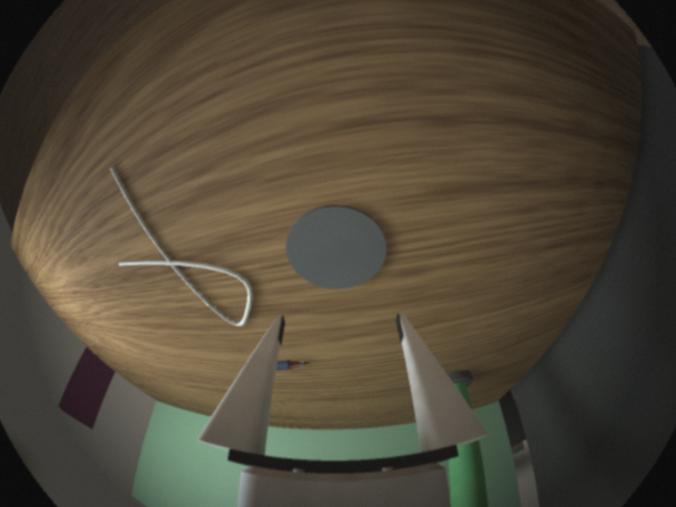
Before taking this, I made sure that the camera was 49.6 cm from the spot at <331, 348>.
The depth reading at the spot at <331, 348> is 49.6 cm.
